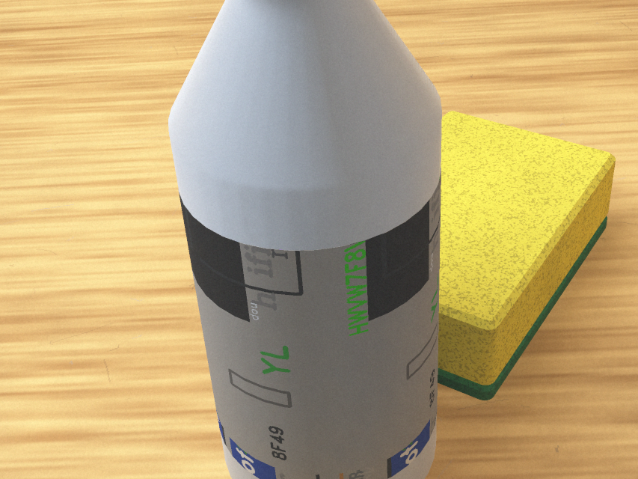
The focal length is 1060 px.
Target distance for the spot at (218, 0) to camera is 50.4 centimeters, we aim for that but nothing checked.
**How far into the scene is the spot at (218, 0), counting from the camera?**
The spot at (218, 0) sits about 57.9 centimeters away.

